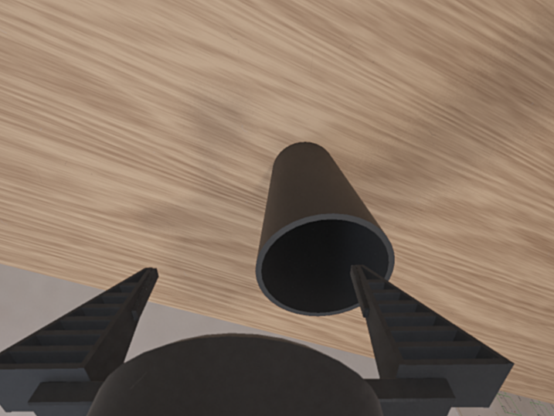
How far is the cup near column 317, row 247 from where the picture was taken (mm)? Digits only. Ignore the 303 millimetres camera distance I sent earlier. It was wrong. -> 220
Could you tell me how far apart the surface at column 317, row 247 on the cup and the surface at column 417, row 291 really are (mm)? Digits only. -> 180
